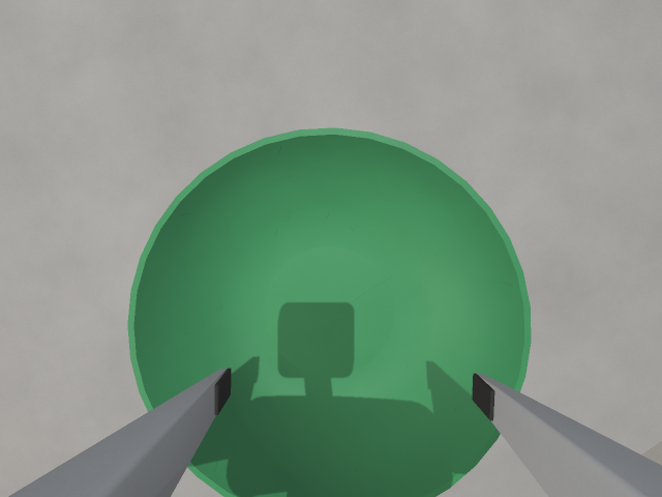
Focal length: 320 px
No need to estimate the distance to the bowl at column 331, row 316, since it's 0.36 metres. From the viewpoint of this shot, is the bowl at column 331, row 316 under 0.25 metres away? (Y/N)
N
